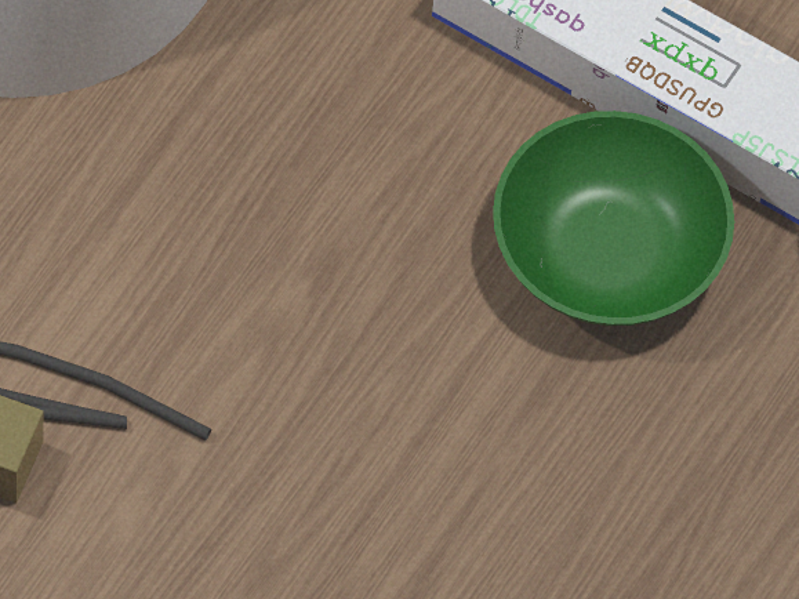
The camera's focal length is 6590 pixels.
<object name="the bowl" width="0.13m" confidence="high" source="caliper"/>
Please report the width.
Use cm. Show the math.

Real size: about 13.0 cm (given)
So the width is 13.0 cm.
